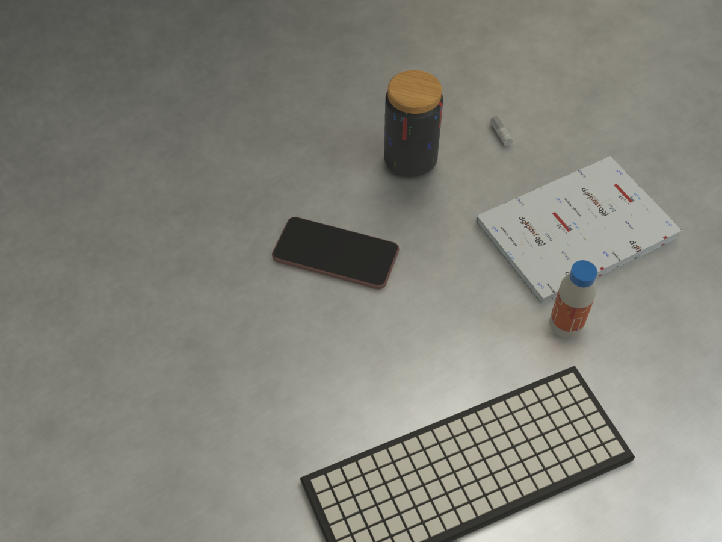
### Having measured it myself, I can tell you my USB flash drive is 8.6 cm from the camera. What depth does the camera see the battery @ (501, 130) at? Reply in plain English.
Seen from the camera, the battery @ (501, 130) lies at a depth of 130.9 cm.

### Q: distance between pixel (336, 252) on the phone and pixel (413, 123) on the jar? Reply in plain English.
A straight line from pixel (336, 252) on the phone to pixel (413, 123) on the jar would be 20 cm long.

